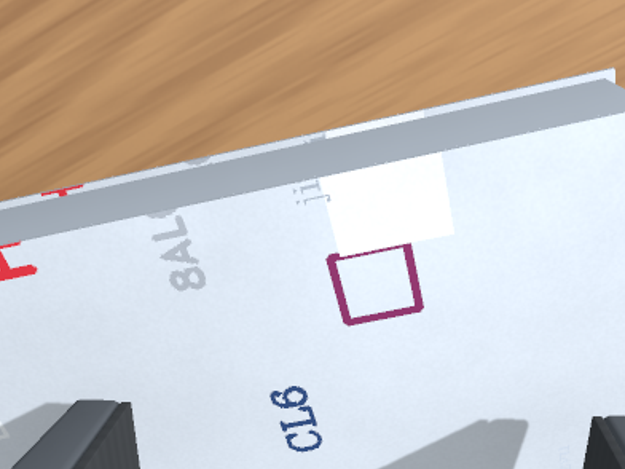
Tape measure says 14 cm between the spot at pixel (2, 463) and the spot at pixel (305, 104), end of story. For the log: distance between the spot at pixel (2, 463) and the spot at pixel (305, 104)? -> 14 cm
